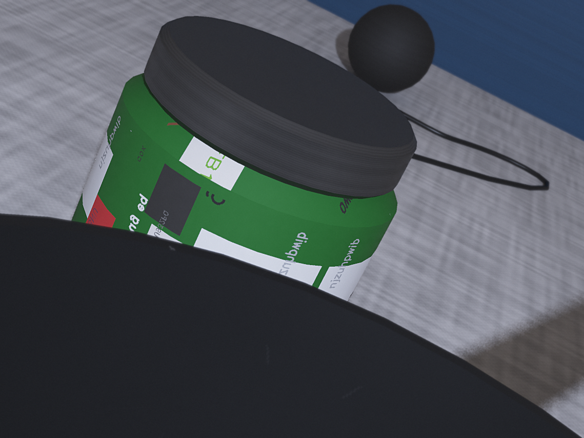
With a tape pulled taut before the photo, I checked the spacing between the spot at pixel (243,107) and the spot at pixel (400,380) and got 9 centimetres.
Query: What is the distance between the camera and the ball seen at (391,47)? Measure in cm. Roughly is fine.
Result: 66
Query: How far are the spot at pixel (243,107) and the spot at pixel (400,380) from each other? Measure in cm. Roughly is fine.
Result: 9
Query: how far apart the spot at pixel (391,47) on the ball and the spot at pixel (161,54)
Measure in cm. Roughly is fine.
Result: 42
